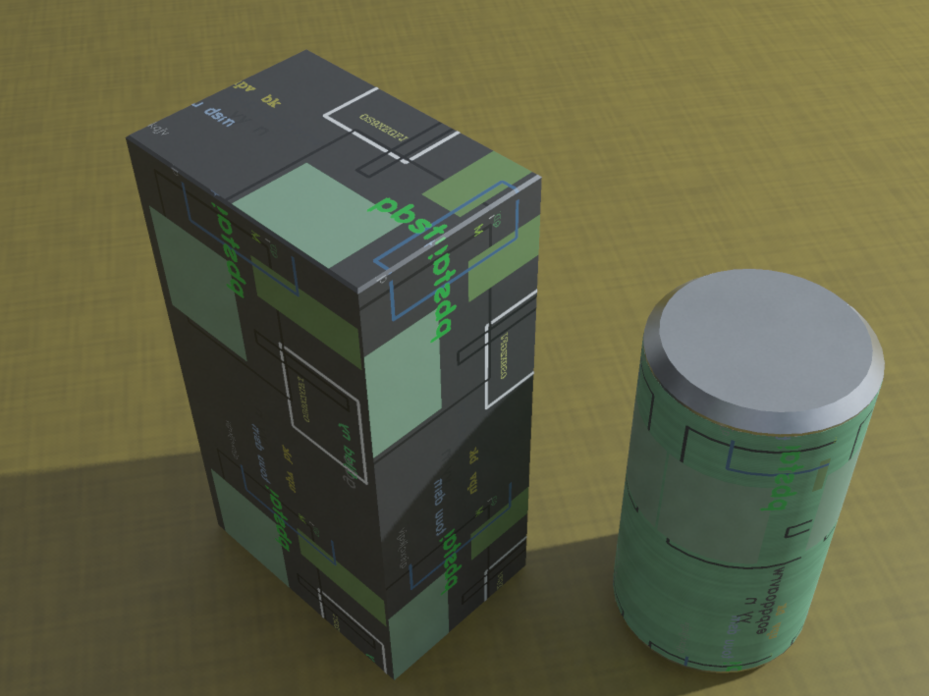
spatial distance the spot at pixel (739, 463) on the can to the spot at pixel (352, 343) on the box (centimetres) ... 10.9
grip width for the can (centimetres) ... 6.3
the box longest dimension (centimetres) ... 19.1
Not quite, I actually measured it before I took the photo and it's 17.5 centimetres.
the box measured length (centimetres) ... 17.5
